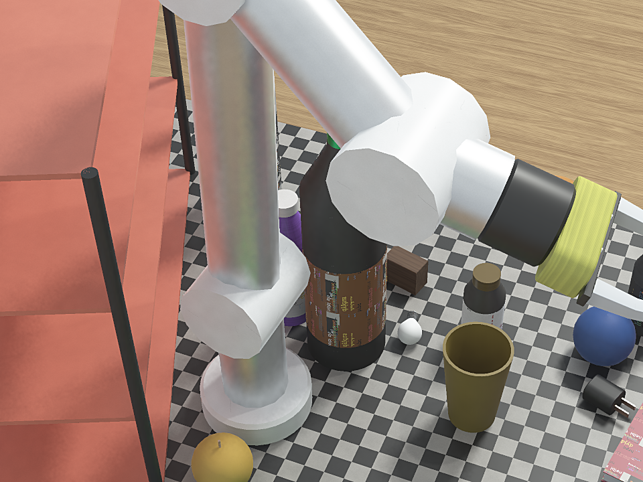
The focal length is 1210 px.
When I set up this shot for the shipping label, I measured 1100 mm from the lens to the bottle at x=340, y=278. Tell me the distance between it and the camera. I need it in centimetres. 110 cm from the camera.
